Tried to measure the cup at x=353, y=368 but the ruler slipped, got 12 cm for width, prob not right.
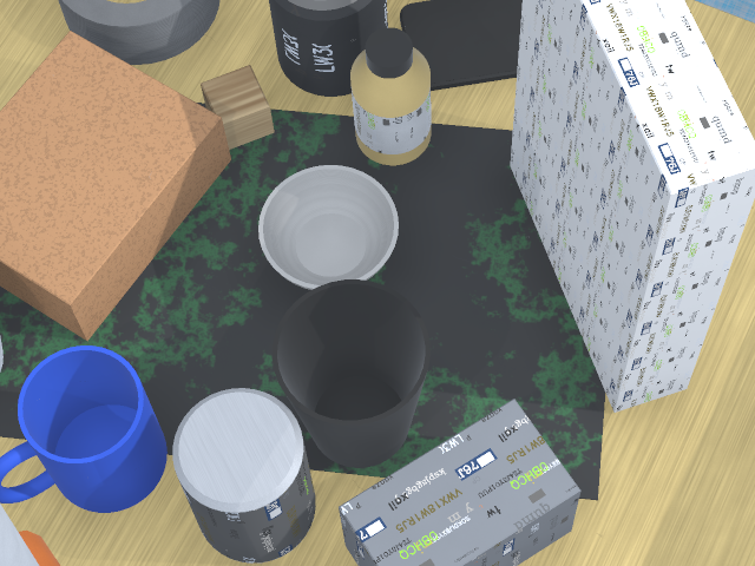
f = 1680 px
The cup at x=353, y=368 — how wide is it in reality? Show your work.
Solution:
Distance ≈ 95.8 cm
Edges: (294, 408), (425, 327)
Size in the image = √((425 − 294)² + (408 − 327)²) = 154 px
Actual size = distance × size in the image ÷ focal length = 95.8 × 154 ÷ 1680 = 8.8 cm
